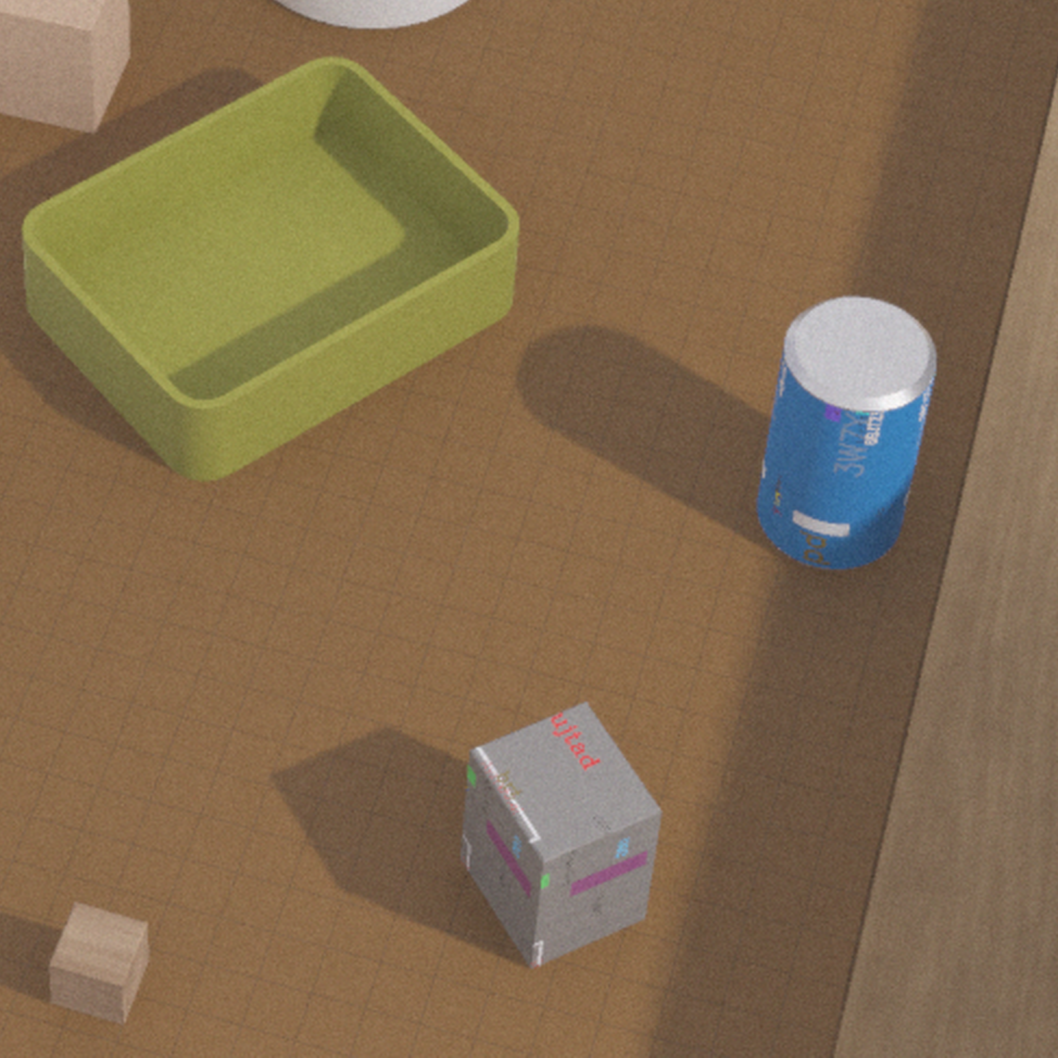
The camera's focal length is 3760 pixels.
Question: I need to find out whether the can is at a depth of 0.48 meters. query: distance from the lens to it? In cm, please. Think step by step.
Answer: Physical size: about 6.4 cm
Endpoints: (772, 417), (917, 449)
Size in the image = sqrt((917 - 772)^2 + (449 - 417)^2) = 148 px
Depth = focal length * physical size / size in the image = 3760 * 6.4 / 148 = 162.6 cm
